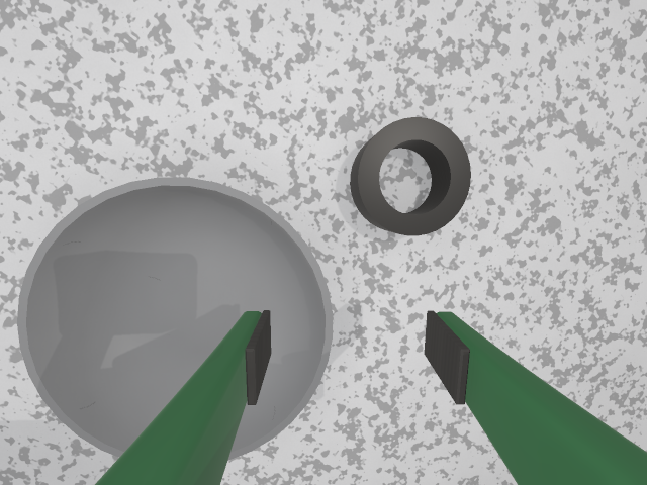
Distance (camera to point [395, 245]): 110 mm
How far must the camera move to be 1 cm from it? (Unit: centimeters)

10 cm

